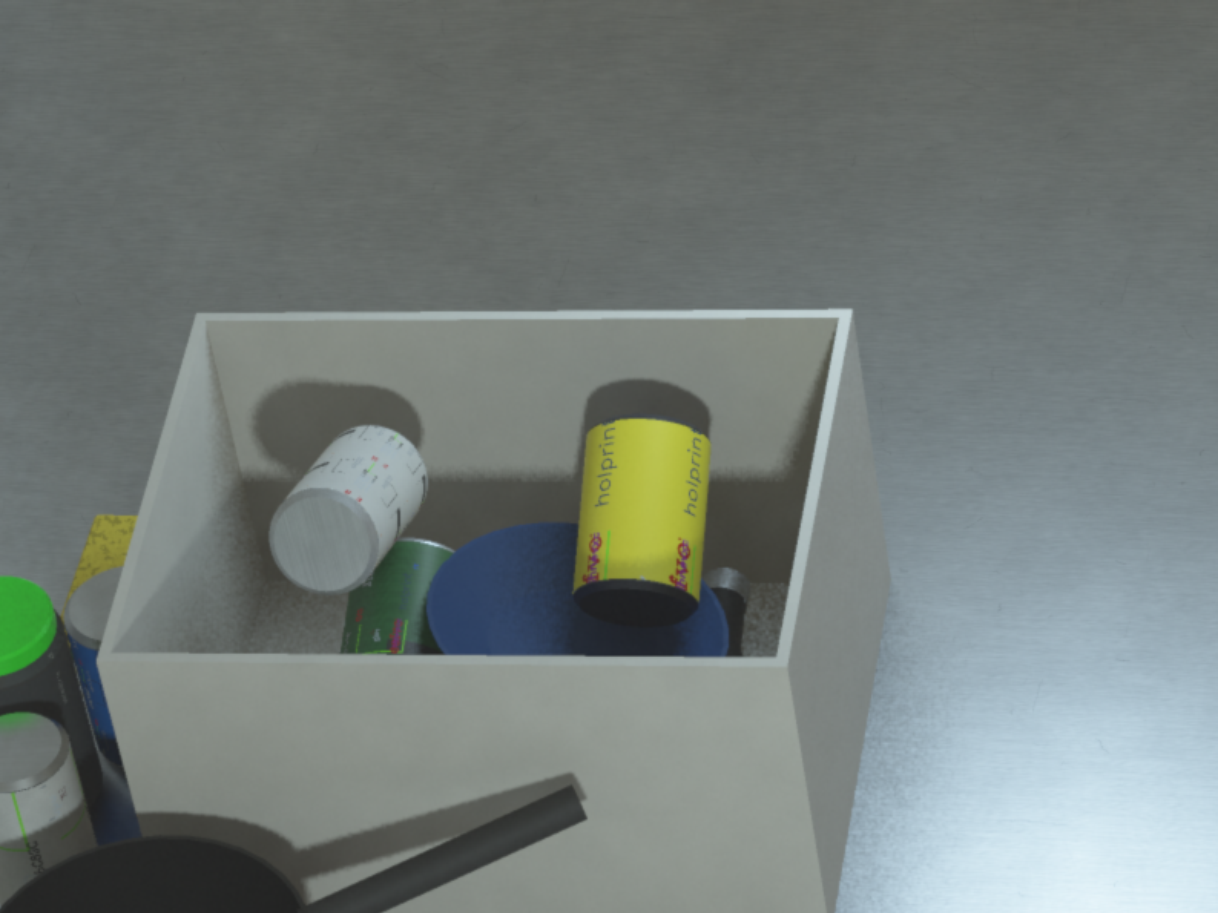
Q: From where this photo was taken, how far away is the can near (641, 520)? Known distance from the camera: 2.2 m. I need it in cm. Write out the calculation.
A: Depth = 220.0 cm (your figure)
There's nothing to calculate: the depth is 220.0 cm.
